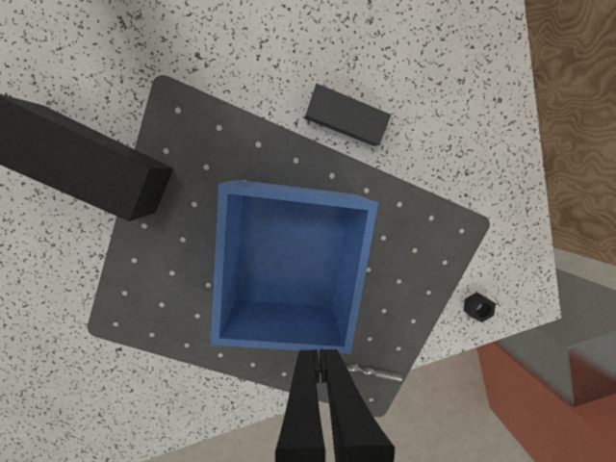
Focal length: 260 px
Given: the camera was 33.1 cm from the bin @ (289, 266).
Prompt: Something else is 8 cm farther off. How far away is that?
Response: That comes to 41.1 cm.

